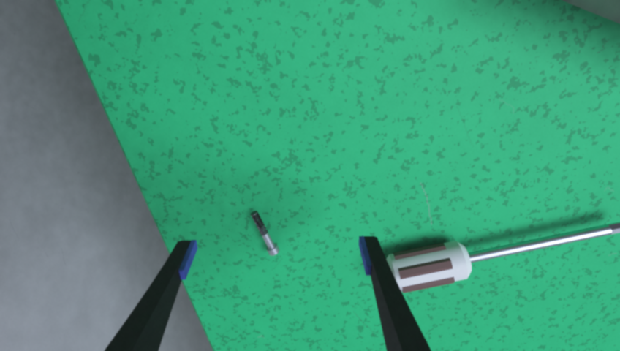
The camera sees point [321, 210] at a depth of 7.8 inches.
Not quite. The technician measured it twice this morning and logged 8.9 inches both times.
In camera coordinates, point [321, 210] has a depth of 8.9 inches.
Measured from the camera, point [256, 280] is 9.8 inches away.
